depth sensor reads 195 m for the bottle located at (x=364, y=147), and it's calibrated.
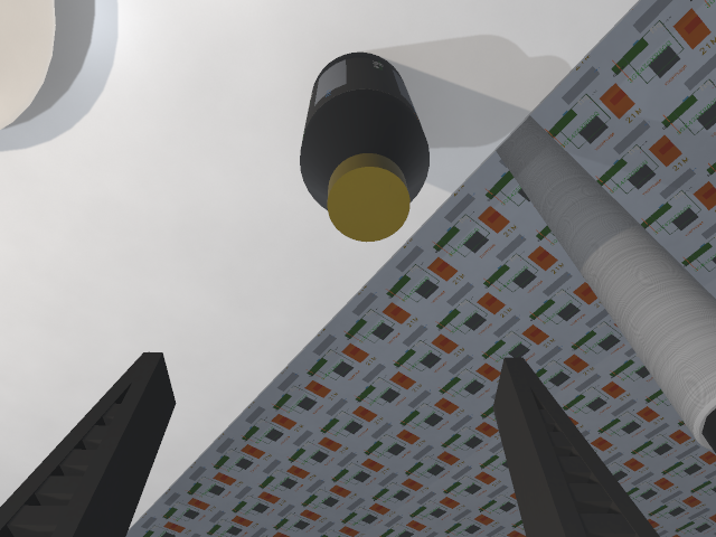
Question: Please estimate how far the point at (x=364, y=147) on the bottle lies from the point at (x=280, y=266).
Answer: 179 millimetres.

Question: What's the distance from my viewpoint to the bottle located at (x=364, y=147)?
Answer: It looks closer to 195 millimetres, so I'd double-check that 195 m.

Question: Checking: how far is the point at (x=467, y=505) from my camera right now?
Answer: 2041 millimetres.

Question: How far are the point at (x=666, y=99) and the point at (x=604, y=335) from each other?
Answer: 706 millimetres.

